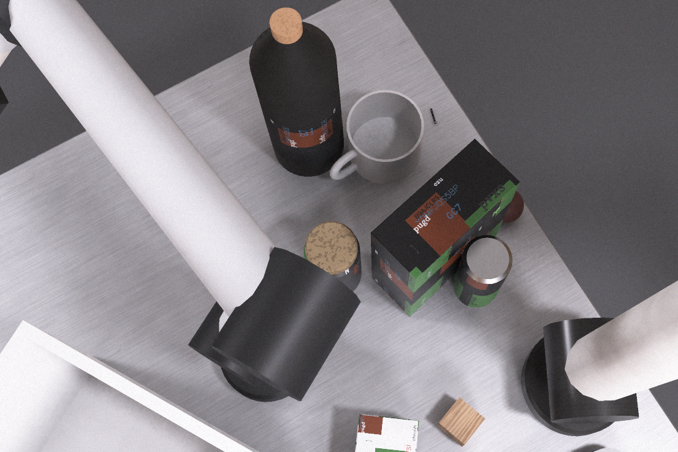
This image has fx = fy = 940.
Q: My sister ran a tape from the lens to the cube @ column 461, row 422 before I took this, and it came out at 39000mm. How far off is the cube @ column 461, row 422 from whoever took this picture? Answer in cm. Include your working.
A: 39000mm can't be right, so I'll go by the picture.
Physical span ≈ 3.6 cm
Edges: (447, 411), (473, 432)
Apparent span = √((473 − 447)² + (432 − 411)²) = 33 px
Distance from the camera = focal length × physical span ÷ apparent span = 940 × 3.6 ÷ 33 = 102.5 cm
